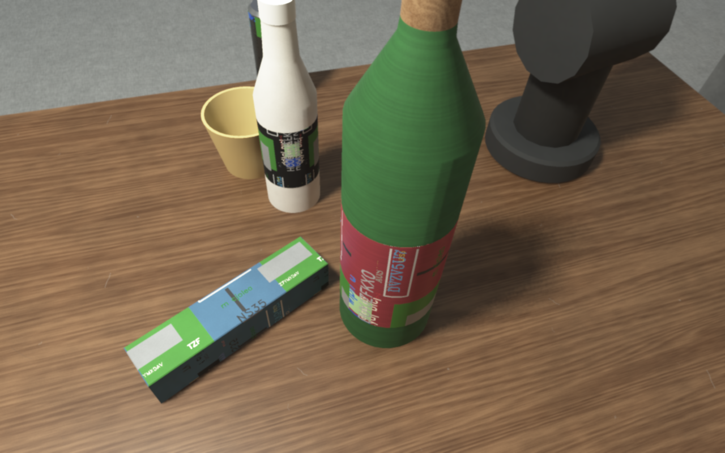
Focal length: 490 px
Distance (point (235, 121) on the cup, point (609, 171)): 46.9cm.
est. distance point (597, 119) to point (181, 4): 214.4cm.
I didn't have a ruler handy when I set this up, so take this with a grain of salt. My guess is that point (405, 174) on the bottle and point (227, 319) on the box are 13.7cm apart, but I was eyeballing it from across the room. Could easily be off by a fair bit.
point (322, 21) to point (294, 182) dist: 192.1cm.
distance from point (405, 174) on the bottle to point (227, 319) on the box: 22.8cm.
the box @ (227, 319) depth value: 42.2cm.
